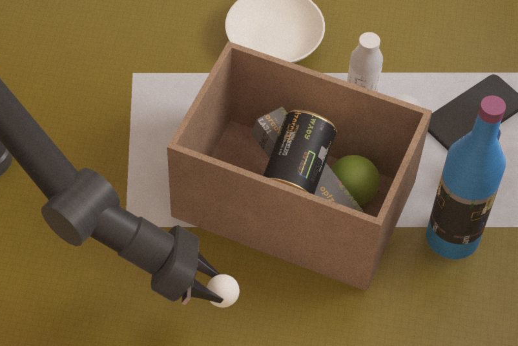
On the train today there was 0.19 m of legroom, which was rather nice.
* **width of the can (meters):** 0.07
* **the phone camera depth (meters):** 1.84
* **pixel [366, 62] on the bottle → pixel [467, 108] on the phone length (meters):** 0.19
